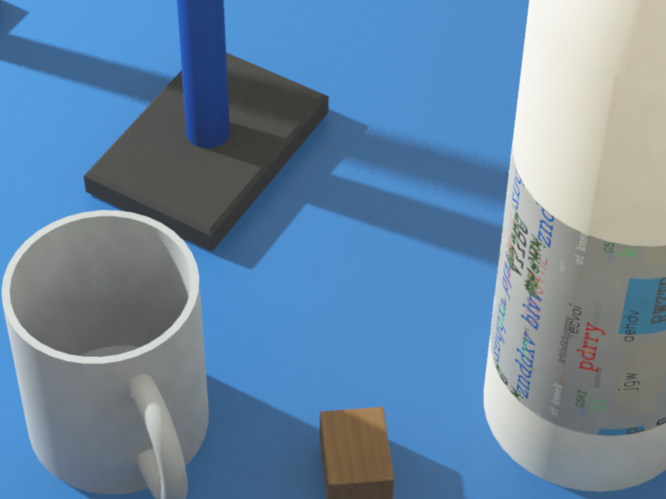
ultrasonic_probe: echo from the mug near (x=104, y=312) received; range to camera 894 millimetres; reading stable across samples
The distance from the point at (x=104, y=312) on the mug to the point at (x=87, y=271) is 33 millimetres.
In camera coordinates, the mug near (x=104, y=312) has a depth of 894 millimetres.
